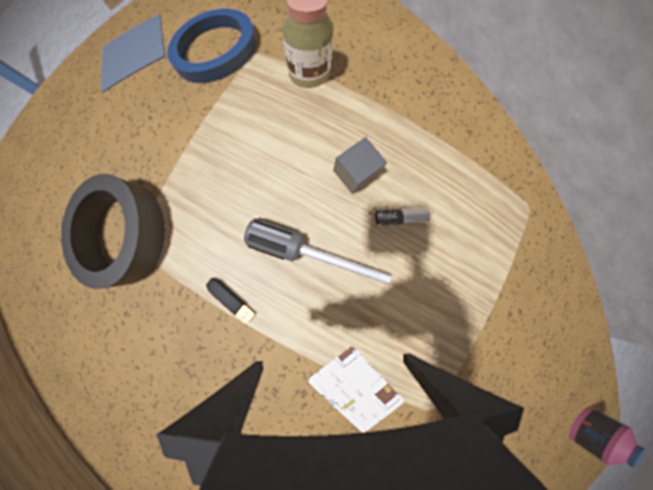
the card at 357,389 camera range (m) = 0.251
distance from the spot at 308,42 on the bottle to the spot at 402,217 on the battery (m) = 0.168
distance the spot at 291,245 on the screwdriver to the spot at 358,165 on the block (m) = 0.083
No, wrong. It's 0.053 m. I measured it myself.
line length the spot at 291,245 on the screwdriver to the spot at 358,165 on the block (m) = 0.053
